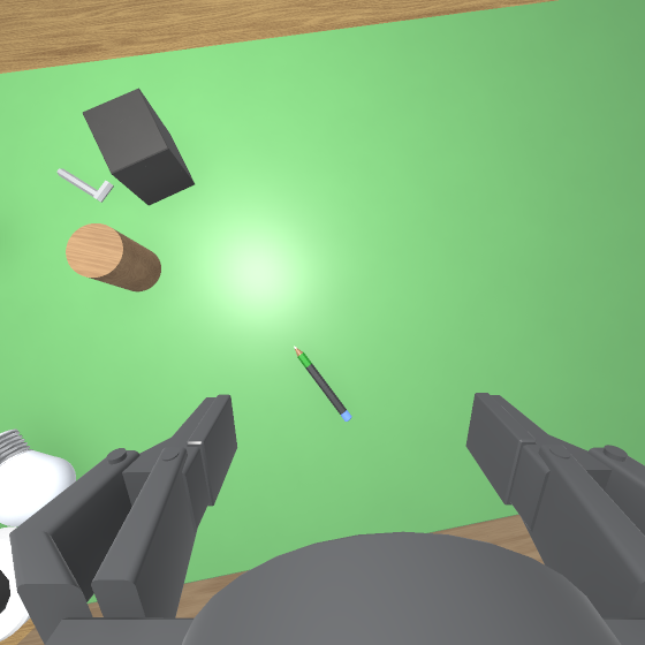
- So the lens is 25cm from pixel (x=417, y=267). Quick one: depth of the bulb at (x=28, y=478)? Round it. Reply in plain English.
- The distance between the lens and the bulb at (x=28, y=478) is 19cm.
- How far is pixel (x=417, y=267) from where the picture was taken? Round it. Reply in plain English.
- The camera sees pixel (x=417, y=267) at a depth of 25cm.
